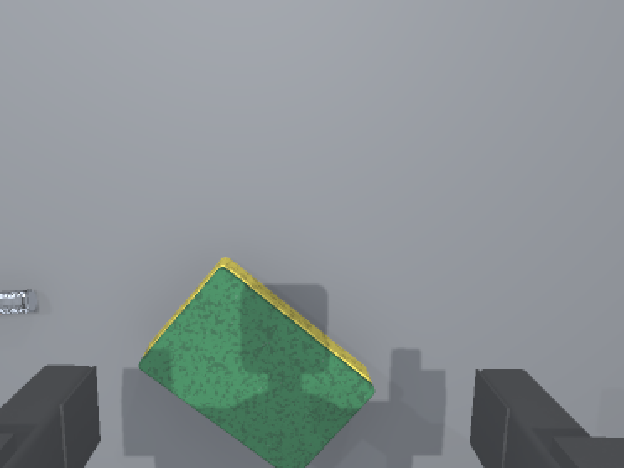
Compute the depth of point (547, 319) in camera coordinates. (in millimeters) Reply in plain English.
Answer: Close to 284 millimetres.
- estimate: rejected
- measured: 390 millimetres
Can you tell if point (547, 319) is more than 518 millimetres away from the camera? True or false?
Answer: false
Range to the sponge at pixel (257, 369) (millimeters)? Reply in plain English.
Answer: 345 millimetres from the camera.
